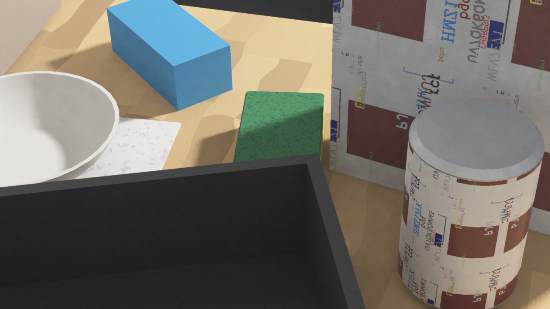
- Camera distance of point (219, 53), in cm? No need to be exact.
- I'd estimate 72 centimetres.
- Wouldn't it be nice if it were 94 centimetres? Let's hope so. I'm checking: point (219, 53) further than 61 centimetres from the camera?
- Yes.
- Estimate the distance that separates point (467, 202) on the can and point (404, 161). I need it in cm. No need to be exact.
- Looks like 13 centimetres.
